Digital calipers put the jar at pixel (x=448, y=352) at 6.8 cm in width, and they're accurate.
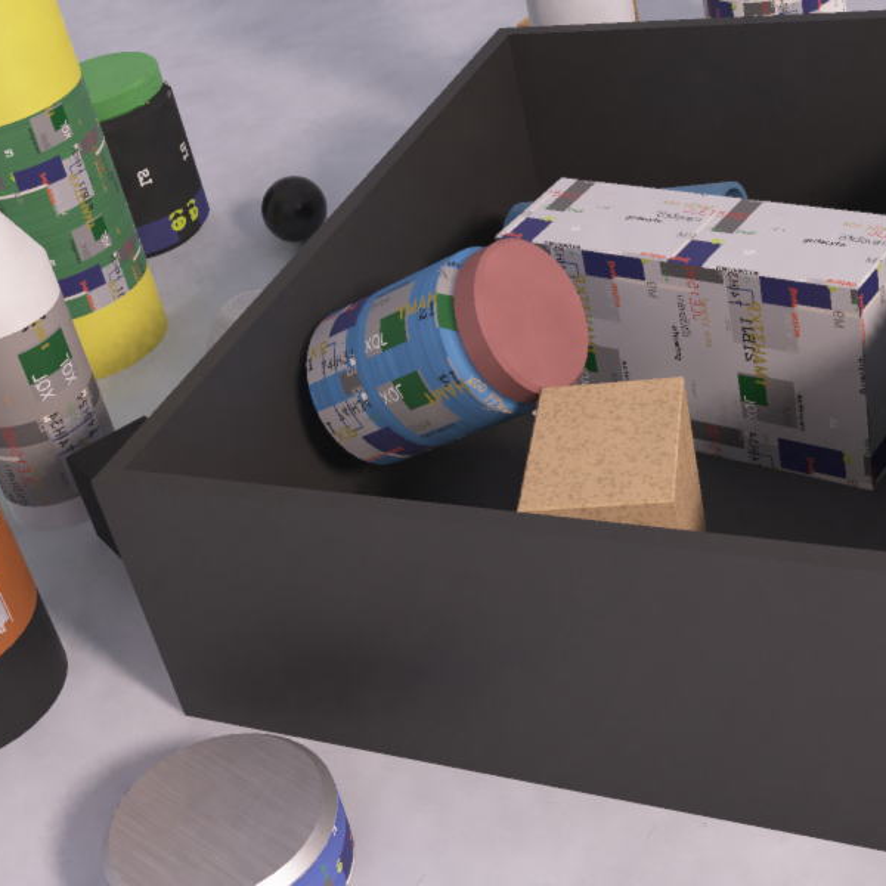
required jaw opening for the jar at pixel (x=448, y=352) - 6.8 cm
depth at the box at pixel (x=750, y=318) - 66.1 cm
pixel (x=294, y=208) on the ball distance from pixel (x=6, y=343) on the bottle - 27 cm
